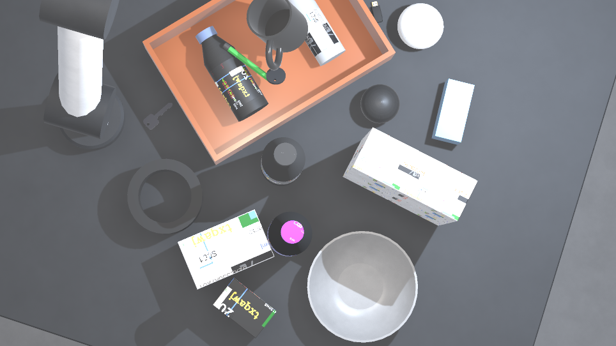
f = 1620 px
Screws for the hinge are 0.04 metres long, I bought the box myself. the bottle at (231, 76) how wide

Approx. 0.05 metres

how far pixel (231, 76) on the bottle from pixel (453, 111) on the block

Approx. 0.32 metres

